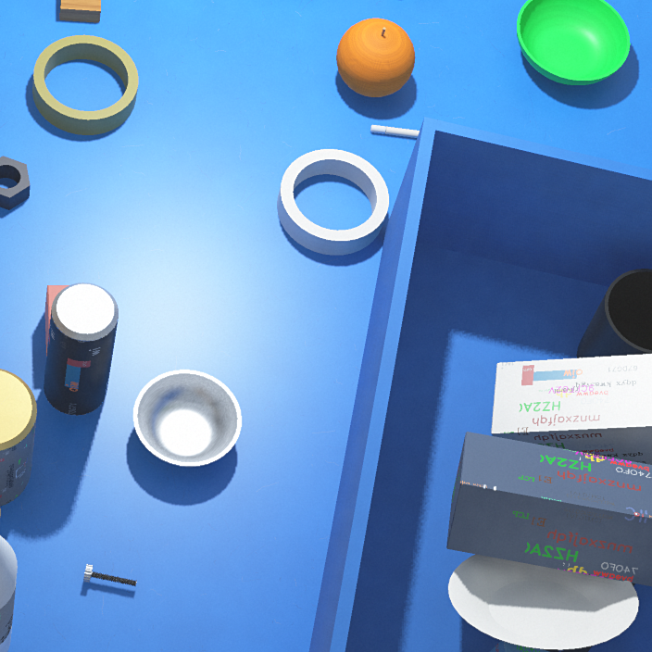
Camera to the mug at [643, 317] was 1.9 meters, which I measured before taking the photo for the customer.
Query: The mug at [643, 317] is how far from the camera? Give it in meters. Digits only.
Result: 1.9
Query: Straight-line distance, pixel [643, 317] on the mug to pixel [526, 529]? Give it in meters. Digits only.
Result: 0.3
